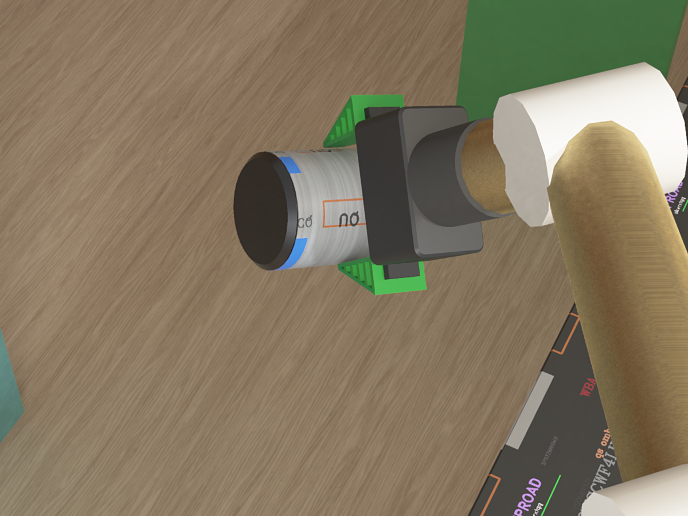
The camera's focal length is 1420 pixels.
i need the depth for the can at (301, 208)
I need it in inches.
33.6 inches
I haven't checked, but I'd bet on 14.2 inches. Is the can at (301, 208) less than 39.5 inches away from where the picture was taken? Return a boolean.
True
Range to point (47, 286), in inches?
93.4 inches
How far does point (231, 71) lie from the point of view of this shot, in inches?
106.1 inches
